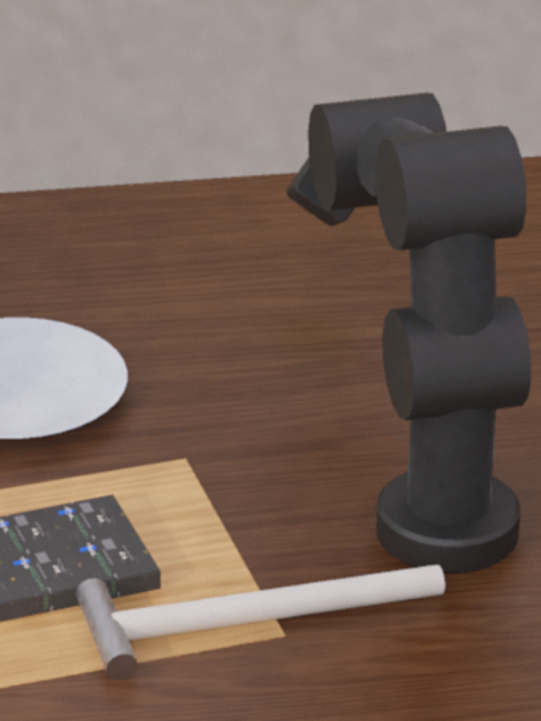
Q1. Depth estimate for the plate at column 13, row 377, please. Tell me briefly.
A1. 3.35 m, roughly.

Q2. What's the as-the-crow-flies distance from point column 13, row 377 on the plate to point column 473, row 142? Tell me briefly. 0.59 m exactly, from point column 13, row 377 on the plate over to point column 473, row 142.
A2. It comes to 0.59 m.

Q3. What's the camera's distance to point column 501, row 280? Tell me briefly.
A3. The camera is 3.55 m from point column 501, row 280.

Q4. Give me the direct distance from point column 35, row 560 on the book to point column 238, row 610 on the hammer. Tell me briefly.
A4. Straight line: 0.19 m.

